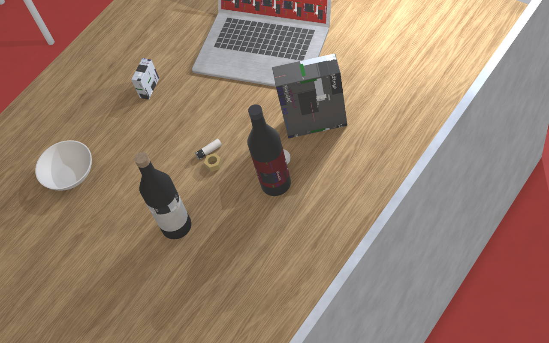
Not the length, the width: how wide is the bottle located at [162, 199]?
0.07 metres
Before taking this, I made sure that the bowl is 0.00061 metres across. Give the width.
Roughly 0.15 metres. The 0.00061 metres figure must have the wrong number or unit.
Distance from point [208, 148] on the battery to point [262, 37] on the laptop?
0.39 metres
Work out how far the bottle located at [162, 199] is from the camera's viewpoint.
1.82 metres
